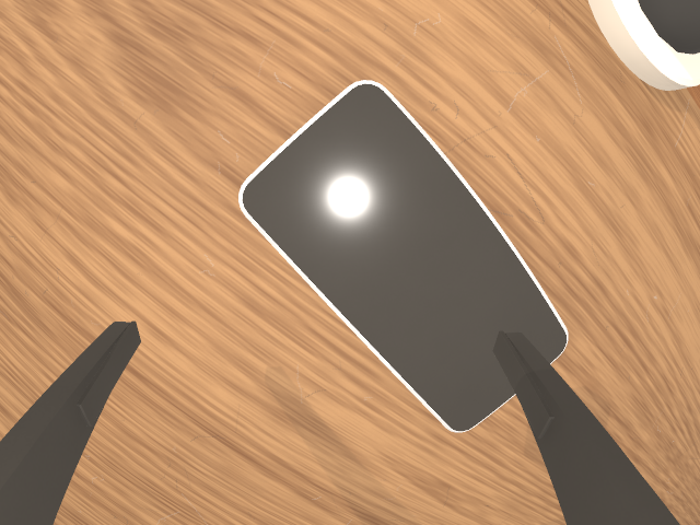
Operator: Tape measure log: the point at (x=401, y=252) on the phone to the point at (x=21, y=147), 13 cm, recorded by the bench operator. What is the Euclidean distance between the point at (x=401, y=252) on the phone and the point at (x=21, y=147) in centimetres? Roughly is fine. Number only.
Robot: 13
